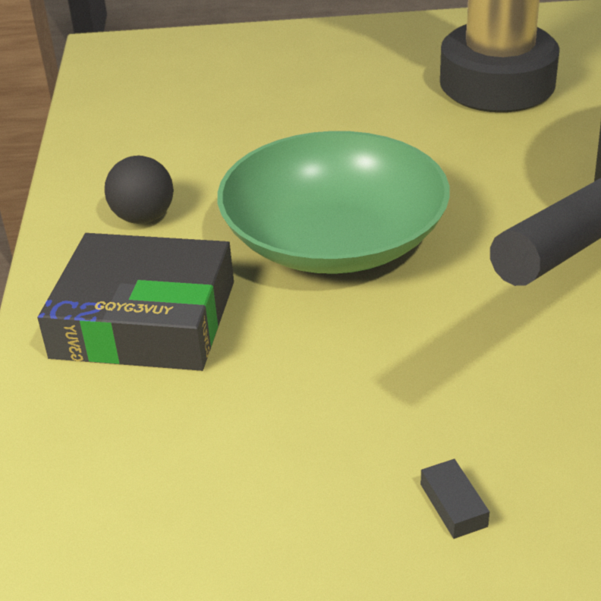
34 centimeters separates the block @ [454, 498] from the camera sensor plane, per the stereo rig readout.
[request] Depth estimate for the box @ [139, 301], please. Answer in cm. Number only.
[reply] 40.4
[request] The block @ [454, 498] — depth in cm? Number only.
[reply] 34
